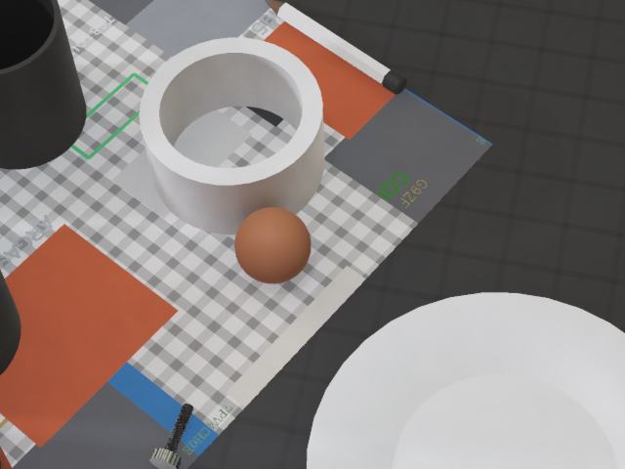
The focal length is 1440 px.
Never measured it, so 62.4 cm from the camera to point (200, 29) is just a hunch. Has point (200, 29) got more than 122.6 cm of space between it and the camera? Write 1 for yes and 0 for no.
0

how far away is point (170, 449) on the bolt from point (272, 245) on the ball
Around 11.4 cm

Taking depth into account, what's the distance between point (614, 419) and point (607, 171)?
Around 15.2 cm

